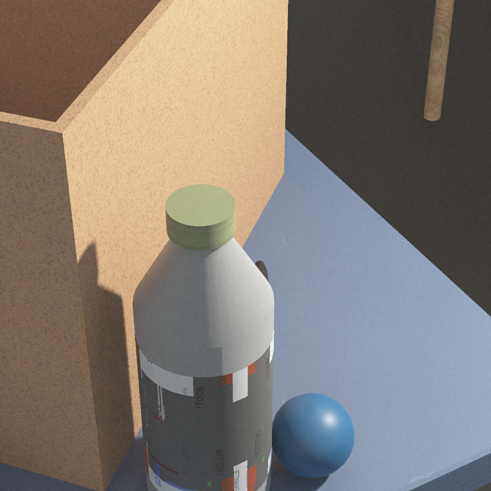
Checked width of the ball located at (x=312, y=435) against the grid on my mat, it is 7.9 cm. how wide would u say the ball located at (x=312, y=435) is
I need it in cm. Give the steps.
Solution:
Real span = 7.9 cm (given)
There's nothing to calculate: the width is 7.9 cm.
